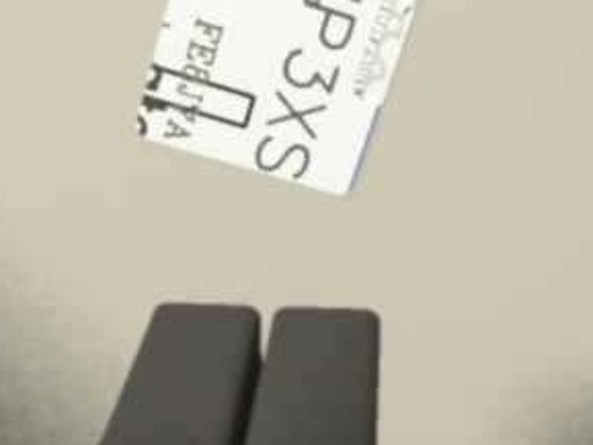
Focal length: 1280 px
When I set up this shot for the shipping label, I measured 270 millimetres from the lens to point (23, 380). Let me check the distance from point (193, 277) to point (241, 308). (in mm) 174
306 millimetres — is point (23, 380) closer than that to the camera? yes
